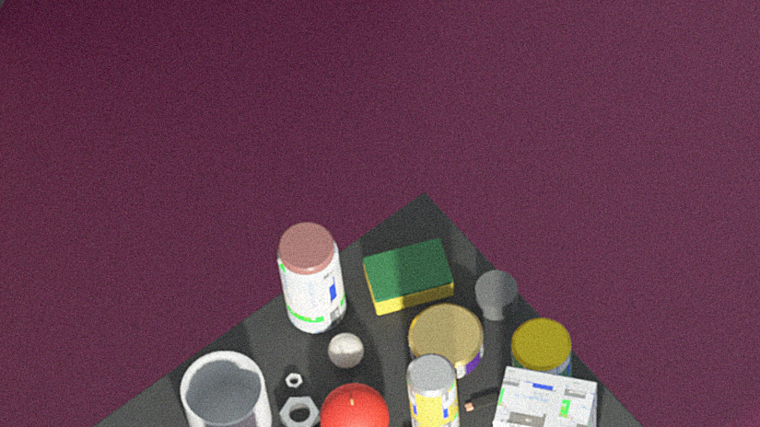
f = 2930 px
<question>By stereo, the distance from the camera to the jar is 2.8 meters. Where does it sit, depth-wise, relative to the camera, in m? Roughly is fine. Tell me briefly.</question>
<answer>Based on your figure, 2.8 meters.</answer>
